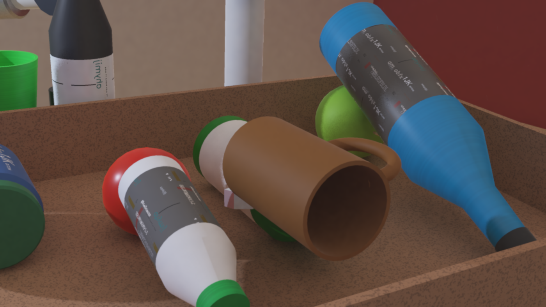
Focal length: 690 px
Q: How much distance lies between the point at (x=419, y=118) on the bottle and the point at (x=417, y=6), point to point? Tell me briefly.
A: ~3758 millimeters
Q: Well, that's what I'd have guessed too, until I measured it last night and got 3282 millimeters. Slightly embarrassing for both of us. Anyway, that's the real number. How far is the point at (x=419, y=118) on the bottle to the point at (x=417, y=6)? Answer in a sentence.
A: I get 3282 millimeters.
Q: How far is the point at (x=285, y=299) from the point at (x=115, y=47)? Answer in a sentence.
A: It comes to 2504 millimeters.
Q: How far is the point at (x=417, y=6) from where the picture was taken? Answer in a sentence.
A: That's 3638 millimeters.
